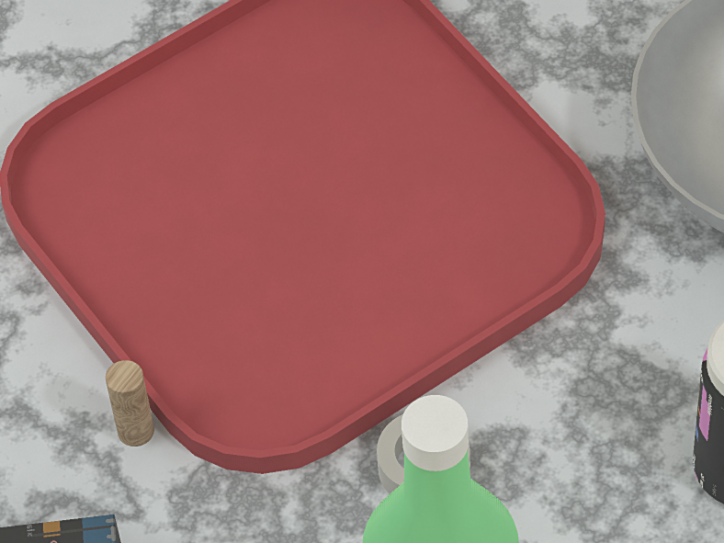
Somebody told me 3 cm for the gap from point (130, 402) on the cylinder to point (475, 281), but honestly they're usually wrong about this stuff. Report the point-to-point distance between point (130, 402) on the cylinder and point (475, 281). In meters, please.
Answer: roughly 0.22 metres
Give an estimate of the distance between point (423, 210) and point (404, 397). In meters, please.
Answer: It's about 0.13 metres.
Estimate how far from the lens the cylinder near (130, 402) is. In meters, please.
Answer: 1.63 metres from the camera.
